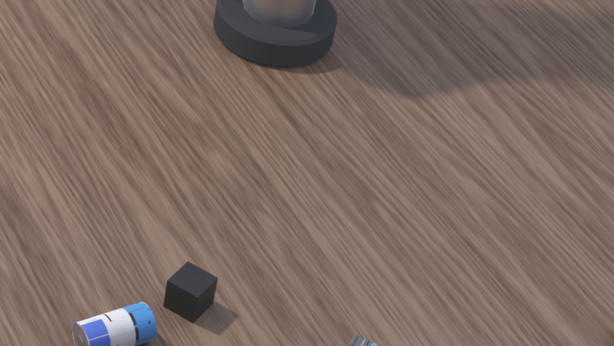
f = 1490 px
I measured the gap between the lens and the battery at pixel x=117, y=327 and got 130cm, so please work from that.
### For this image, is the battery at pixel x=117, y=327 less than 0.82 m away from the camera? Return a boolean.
false

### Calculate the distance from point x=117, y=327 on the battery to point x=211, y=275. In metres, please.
0.11 m

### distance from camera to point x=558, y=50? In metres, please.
1.83 m

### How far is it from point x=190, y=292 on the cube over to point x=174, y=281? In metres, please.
0.02 m

